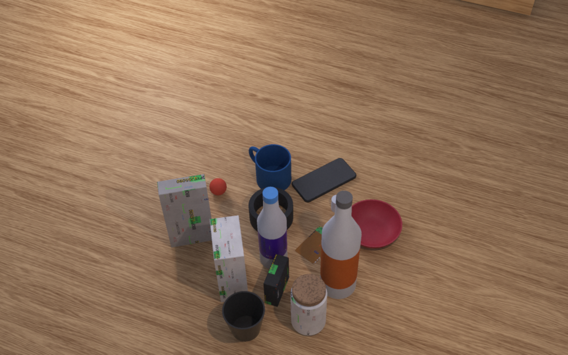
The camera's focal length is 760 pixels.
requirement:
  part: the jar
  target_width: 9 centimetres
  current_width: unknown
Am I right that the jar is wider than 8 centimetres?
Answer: No.
